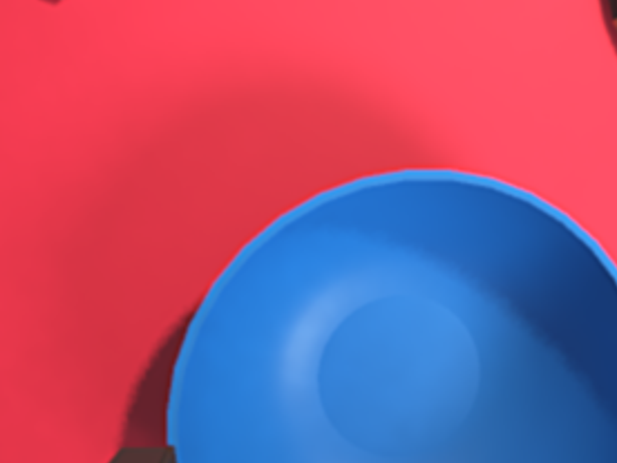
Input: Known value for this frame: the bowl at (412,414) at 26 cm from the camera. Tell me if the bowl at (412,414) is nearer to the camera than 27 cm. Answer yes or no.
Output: yes
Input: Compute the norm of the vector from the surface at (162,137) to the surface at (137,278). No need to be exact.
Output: 5 cm
